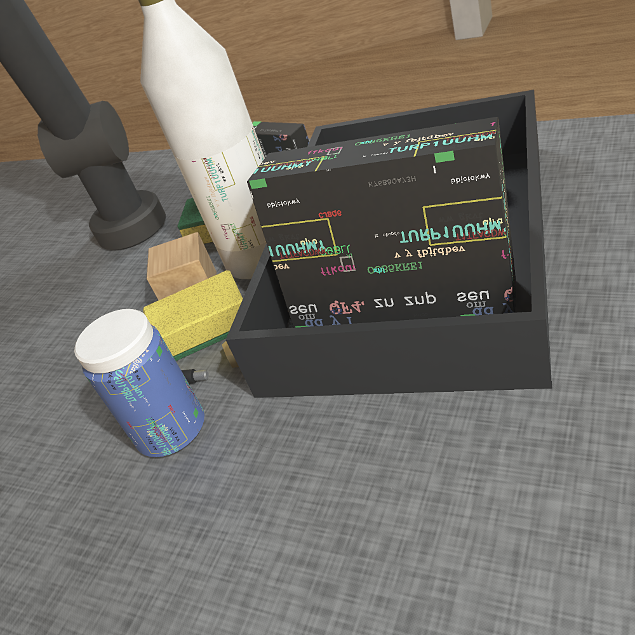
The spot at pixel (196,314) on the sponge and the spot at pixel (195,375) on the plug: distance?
2.6 in

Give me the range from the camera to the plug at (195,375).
26.1 in

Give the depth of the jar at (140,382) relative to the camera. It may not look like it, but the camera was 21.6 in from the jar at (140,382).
21.6 in

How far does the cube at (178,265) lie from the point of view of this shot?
28.7 in

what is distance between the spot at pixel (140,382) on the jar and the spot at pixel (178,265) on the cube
8.2 in

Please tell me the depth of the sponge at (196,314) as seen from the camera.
27.3 in

